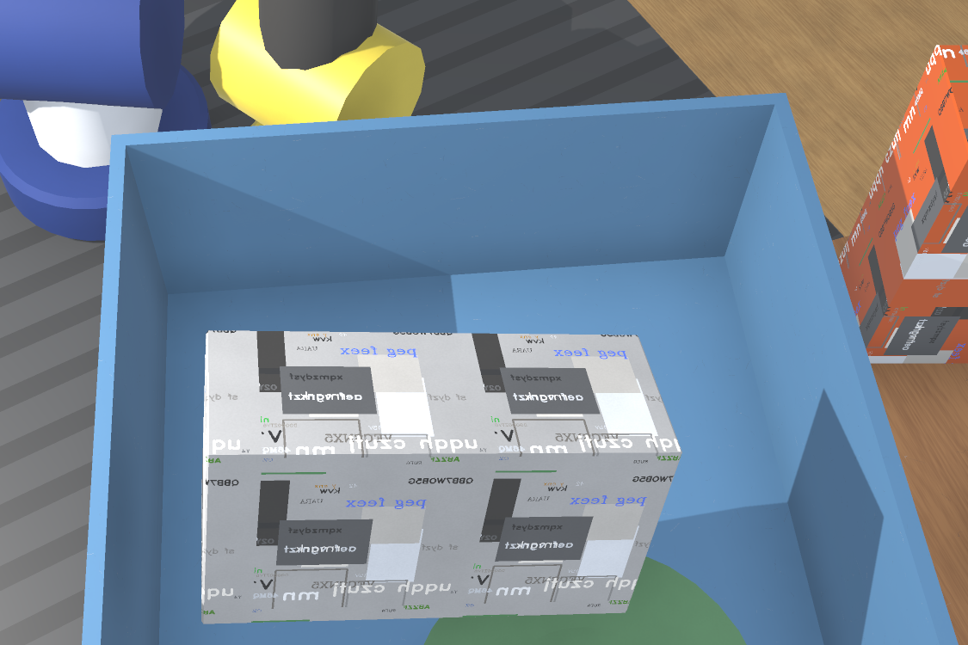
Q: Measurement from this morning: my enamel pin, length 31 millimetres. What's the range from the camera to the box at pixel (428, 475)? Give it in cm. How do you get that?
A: Real size ≈ 16.7 cm
Endpoints: (202, 477), (673, 477)
Size in the image = 673 - 202 = 471 px
Focal length ≈ 1330 px
Depth = focal length · real size / size in the image = 1330 · 16.7 / 471 = 47.2 cm
